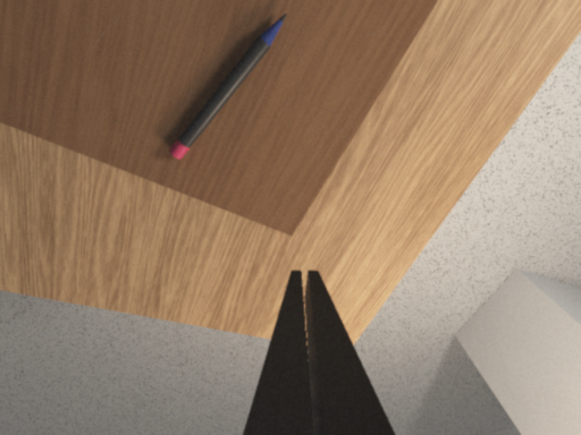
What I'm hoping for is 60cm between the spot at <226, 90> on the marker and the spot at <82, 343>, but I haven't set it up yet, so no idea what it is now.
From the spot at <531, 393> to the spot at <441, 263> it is 60cm.
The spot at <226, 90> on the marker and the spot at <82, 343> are 162.8cm apart.
